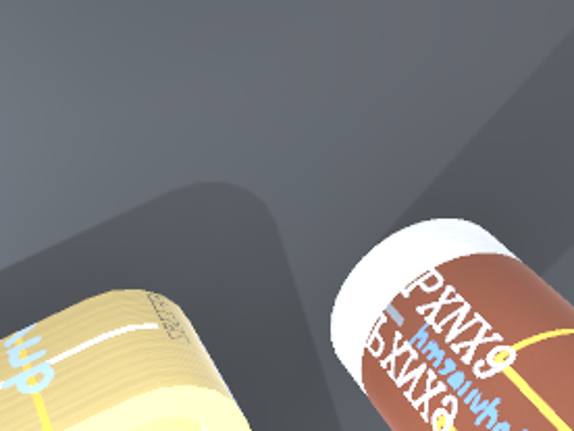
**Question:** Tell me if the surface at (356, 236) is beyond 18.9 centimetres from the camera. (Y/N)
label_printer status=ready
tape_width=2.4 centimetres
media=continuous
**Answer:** Y.

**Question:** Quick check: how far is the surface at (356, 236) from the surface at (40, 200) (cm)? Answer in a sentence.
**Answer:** The 3D distance between the surface at (356, 236) and the surface at (40, 200) comes to 7 centimetres.

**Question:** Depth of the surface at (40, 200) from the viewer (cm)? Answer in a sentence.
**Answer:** The depth at the surface at (40, 200) is 19.1 centimetres.

